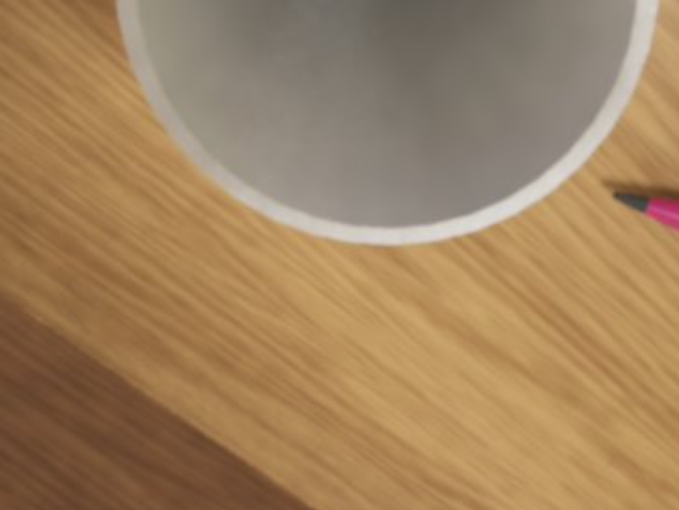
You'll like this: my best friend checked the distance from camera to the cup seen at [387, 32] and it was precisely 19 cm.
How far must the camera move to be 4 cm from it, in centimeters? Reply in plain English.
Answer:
That comes to 15 cm.
